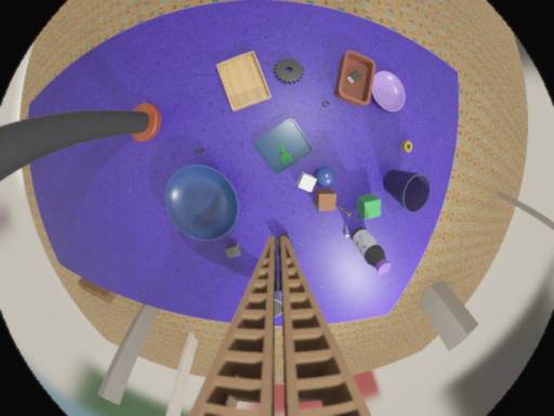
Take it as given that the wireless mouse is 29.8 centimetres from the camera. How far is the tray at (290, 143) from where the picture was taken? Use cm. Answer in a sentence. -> The camera is 35.3 centimetres from the tray at (290, 143).
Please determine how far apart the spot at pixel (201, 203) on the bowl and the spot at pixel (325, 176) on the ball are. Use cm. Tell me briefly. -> roughly 27.5 centimetres
